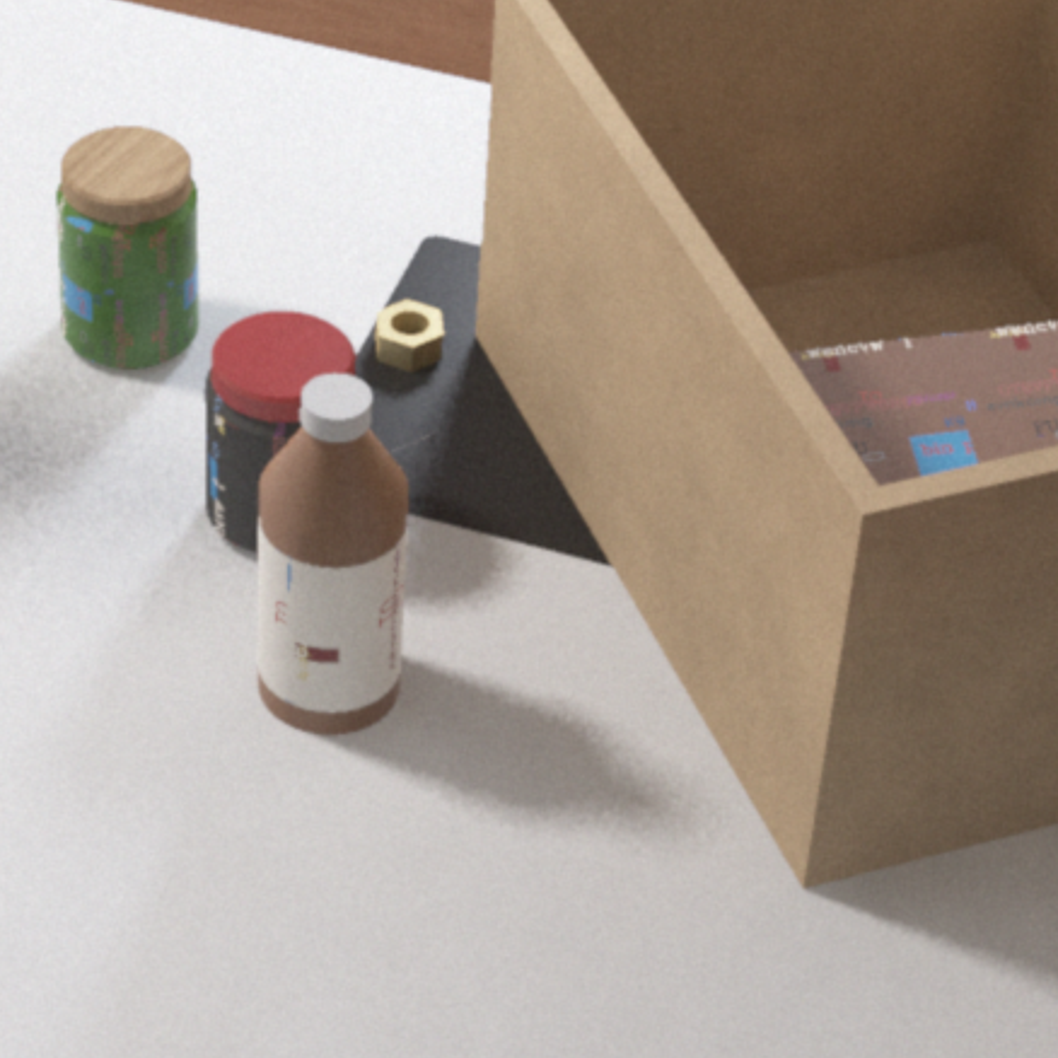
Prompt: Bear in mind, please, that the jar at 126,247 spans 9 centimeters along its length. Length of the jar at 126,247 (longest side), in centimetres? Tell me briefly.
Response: 9 centimeters end to end.

